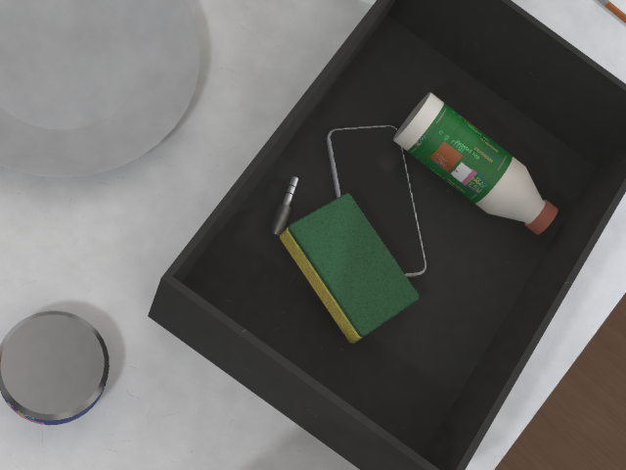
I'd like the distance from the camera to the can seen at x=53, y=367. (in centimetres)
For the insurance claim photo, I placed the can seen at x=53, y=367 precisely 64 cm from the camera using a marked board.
64

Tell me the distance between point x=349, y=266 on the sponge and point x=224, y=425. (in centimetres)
13

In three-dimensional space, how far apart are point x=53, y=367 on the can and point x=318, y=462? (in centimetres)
18

